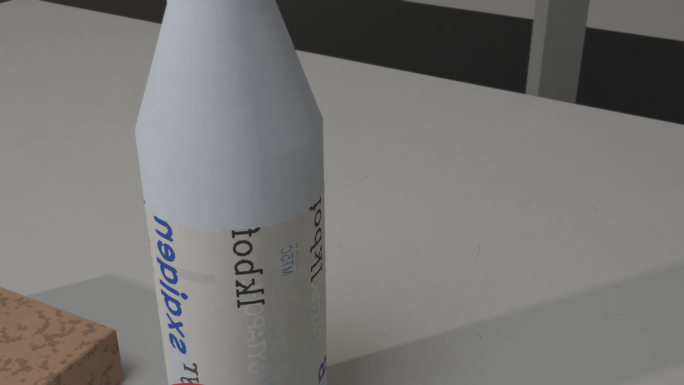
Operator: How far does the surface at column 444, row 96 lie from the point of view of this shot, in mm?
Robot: I'd estimate 670 millimetres.
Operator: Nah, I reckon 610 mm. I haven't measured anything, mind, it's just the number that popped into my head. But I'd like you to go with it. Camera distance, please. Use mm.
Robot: About 670 millimetres.
